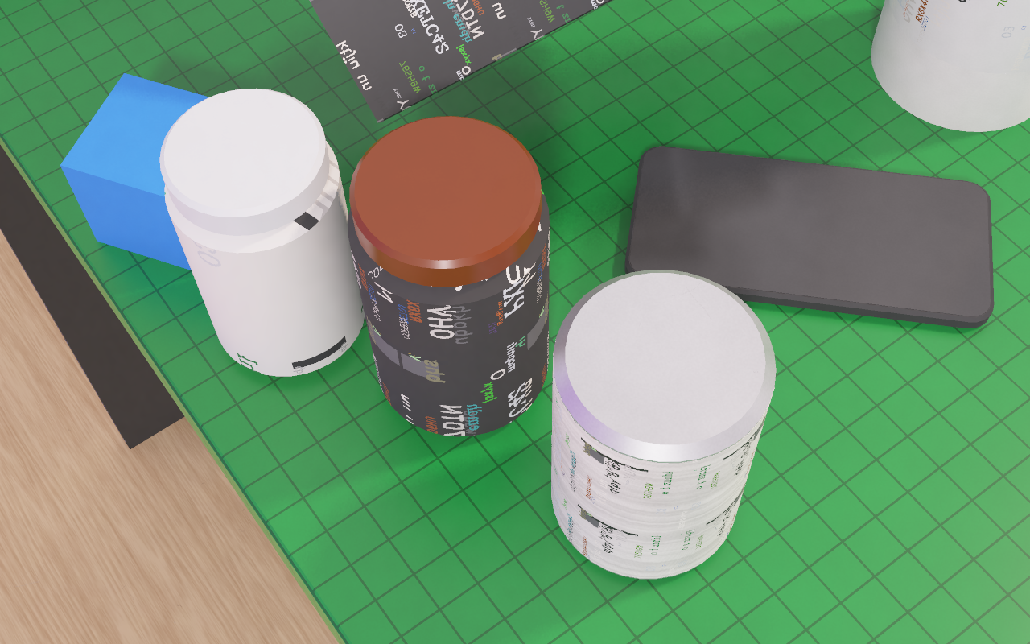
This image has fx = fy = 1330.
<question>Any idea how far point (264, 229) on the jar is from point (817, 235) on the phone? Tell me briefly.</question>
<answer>Around 0.25 metres, point to point.</answer>
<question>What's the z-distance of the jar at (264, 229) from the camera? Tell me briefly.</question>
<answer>0.476 metres.</answer>
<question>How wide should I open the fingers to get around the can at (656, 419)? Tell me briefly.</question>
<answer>roughly 0.071 metres</answer>
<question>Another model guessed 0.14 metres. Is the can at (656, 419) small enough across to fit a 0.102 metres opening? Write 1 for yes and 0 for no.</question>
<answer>1</answer>
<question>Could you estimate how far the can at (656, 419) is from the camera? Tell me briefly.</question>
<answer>Looks like 0.427 metres.</answer>
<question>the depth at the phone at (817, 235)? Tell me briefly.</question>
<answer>0.589 metres from the camera.</answer>
